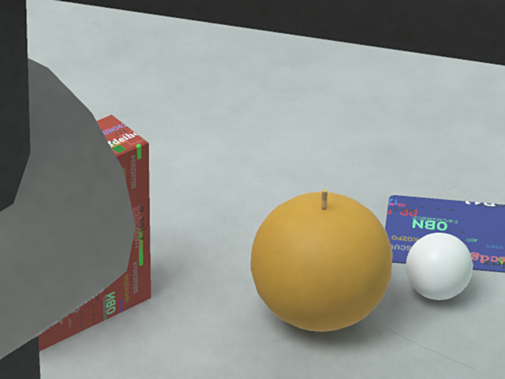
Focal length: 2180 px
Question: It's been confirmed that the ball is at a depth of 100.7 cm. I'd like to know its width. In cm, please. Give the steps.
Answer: Depth = 100.7 cm, as given
Endpoints: (405, 266), (472, 266)
Apparent size = 472 - 405 = 67 px
Physical size = depth * apparent size / focal length = 100.7 * 67 / 2180 = 3.1 cm
